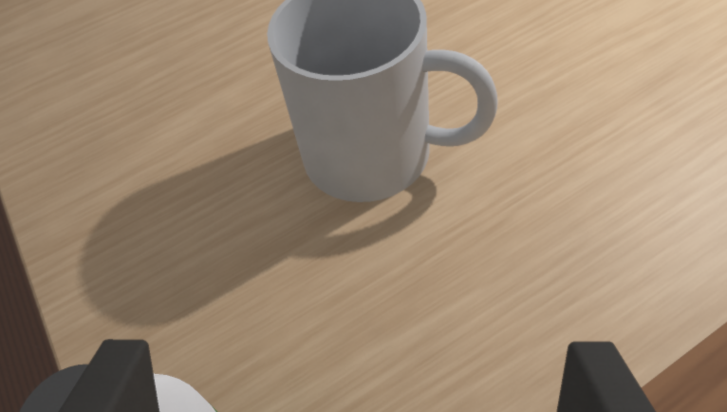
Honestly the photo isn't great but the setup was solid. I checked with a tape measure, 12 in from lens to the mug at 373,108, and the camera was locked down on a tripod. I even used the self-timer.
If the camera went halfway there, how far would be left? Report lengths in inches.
6 in

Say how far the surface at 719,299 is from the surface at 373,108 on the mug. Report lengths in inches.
about 7.8 in

